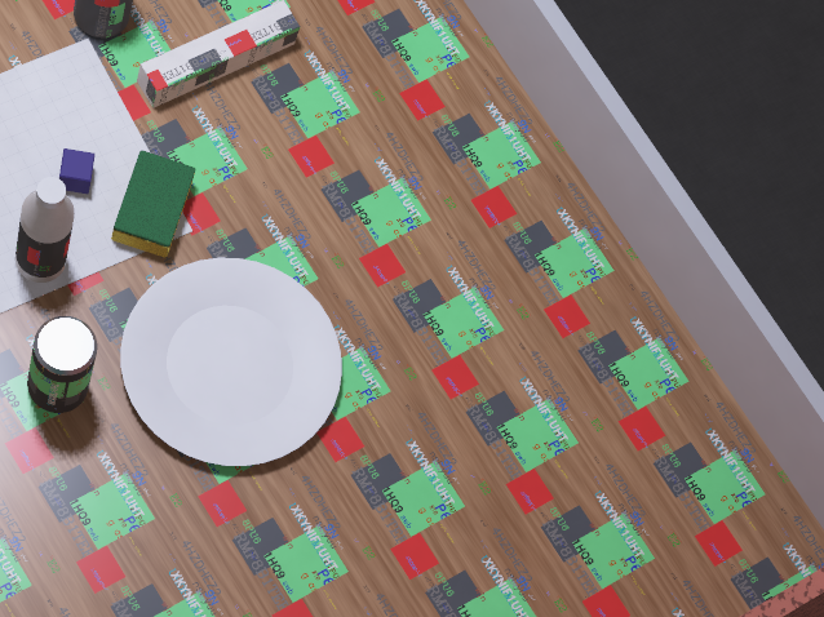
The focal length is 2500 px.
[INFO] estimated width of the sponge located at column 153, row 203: 0.06 metres.
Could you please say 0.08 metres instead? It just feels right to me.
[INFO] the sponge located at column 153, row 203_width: 0.06 metres.
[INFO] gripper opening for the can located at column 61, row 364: 0.06 metres.
